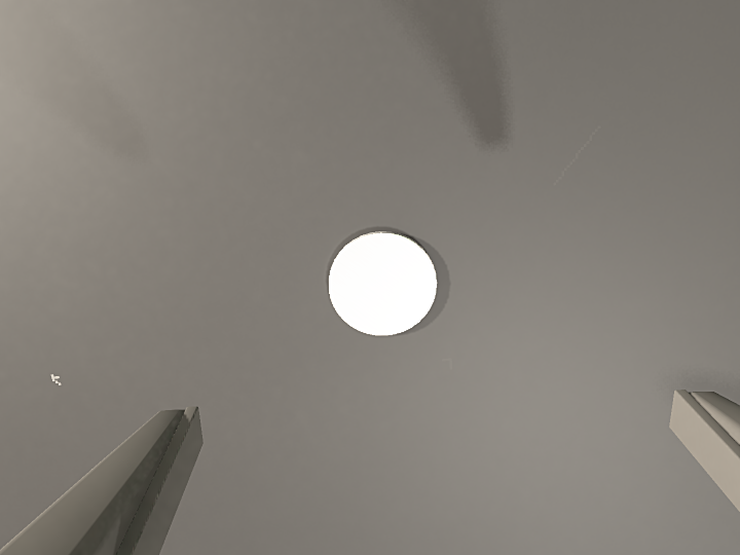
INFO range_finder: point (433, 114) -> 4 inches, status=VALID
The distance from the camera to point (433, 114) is 4 inches.
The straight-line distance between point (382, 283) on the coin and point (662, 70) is 2 inches.
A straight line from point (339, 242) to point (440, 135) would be 1 inch long.
